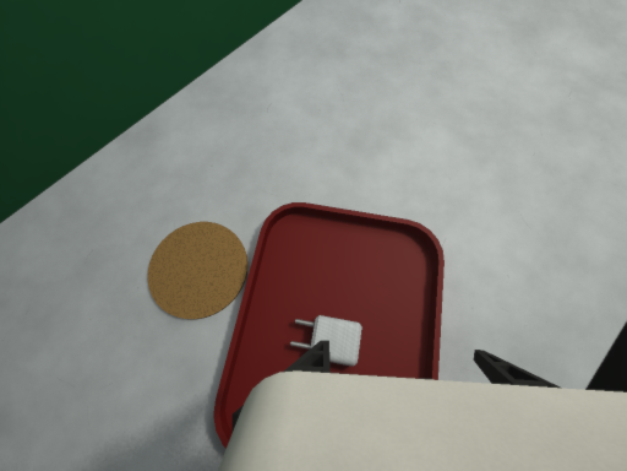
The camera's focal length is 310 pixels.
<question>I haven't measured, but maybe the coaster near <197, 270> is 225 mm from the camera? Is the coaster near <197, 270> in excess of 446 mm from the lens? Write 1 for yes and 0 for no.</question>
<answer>0</answer>
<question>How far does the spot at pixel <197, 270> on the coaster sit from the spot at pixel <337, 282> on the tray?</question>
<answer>Between the spot at pixel <337, 282> on the tray and the spot at pixel <197, 270> on the coaster, the distance is 136 mm.</answer>
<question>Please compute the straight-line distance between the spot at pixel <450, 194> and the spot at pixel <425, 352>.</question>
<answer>The segment joining the spot at pixel <450, 194> and the spot at pixel <425, 352> has a length of 163 mm.</answer>
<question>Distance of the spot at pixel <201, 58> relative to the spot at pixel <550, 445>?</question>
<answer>In the real scene, the spot at pixel <550, 445> and the spot at pixel <201, 58> are separated by 878 mm, point to point.</answer>
